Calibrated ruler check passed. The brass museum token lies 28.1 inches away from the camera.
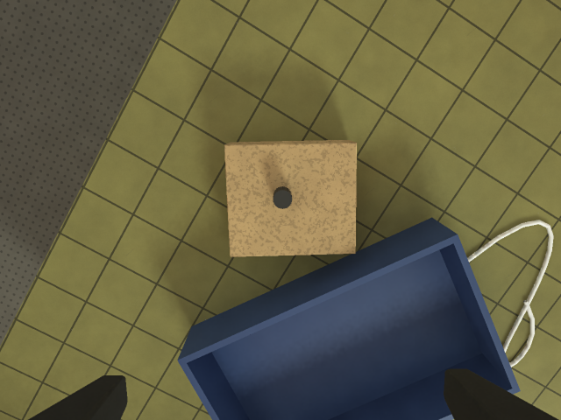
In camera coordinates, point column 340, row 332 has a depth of 19.3 inches.
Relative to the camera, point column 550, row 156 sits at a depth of 17.8 inches.
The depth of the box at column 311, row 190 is 16 inches.
